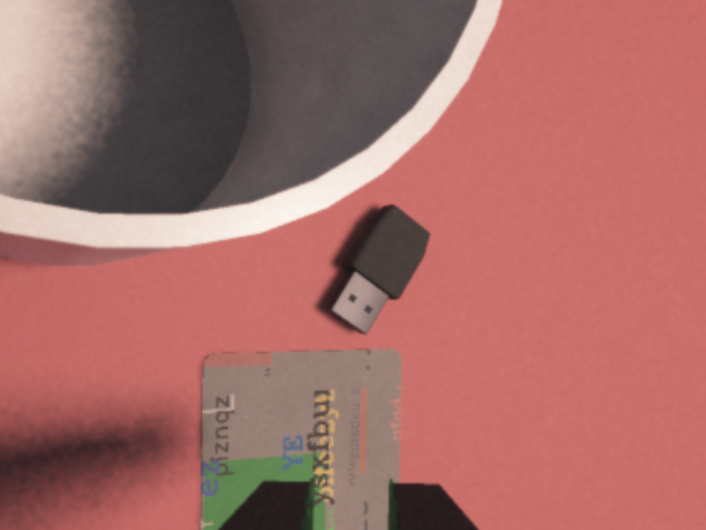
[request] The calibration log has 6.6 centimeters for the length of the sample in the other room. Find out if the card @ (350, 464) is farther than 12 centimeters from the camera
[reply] yes
